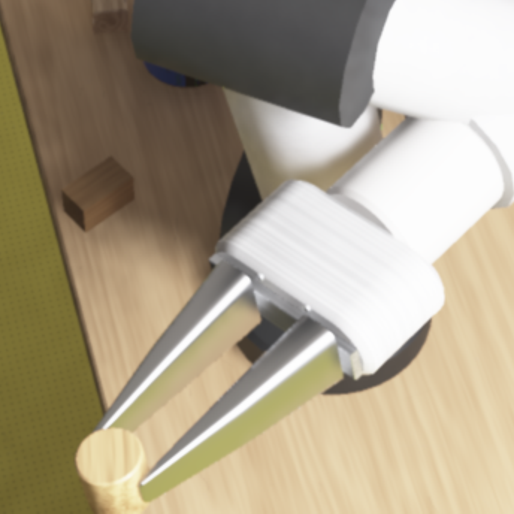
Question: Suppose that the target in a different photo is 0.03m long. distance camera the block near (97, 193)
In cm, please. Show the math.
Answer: Physical size ≈ 4.9 cm
Edge pixels: (68, 214), (127, 173)
Apparent size = sqrt((127 - 68)^2 + (214 - 173)^2) = 72 px
Focal length ≈ 2580 px
Distance = focal length * physical size / apparent size = 2580 * 4.9 / 72 = 175.6 cm
